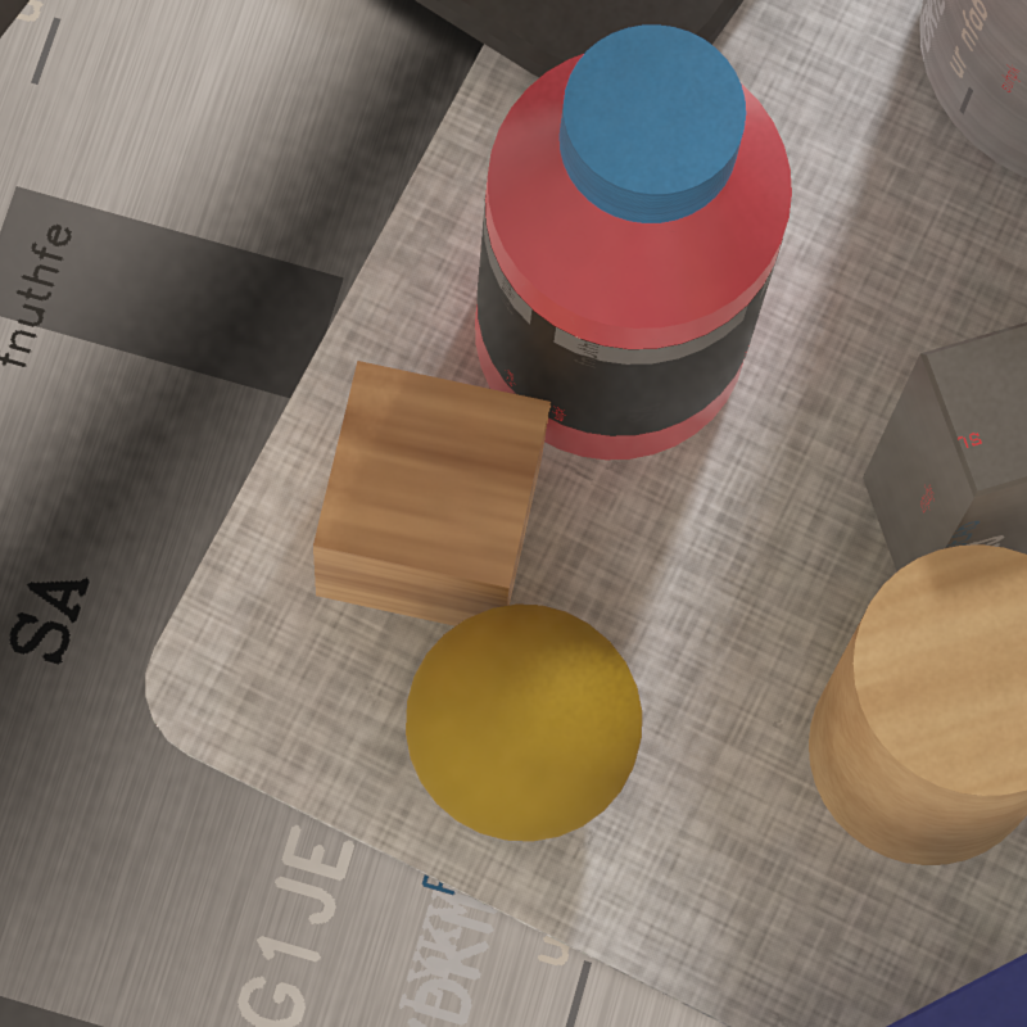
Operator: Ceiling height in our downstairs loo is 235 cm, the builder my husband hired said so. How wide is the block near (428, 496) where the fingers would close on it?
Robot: 3.6 cm
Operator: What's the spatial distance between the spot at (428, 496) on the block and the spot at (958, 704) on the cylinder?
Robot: 10.4 cm
